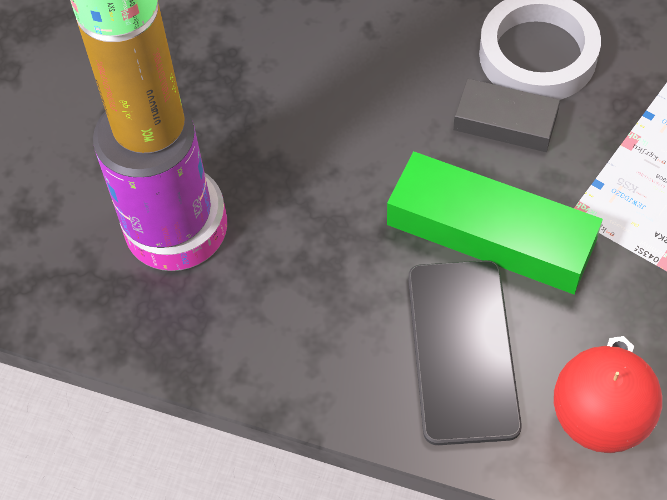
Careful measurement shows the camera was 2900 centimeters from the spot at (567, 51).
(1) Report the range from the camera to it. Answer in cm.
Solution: 2900 centimeters can't be right. It looks like about 113.6 centimeters.
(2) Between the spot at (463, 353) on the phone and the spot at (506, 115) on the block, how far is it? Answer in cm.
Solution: 21.9 centimeters
